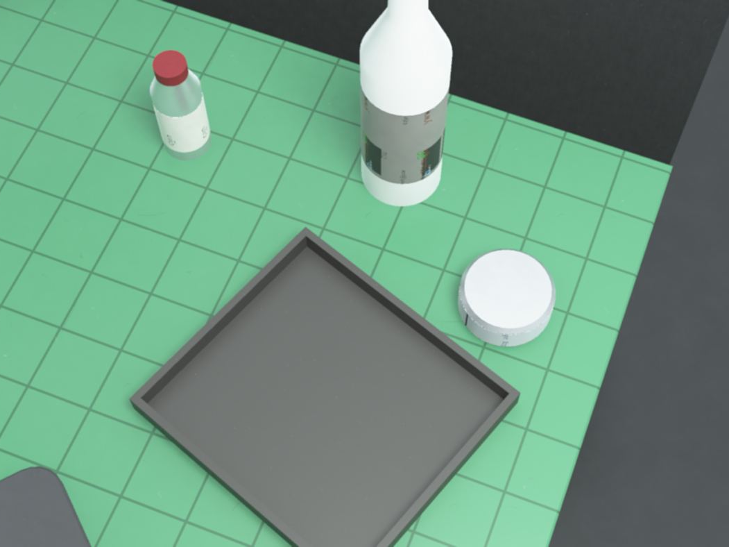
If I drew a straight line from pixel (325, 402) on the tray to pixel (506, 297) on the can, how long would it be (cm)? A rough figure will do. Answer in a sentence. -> That's roughly 18 cm.
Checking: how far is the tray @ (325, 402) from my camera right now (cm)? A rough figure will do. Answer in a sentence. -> It's 108 cm away.
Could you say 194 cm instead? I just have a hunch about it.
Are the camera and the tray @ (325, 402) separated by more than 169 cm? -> No
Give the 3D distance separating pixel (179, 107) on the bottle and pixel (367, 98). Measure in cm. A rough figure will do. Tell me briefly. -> 18 cm or so.
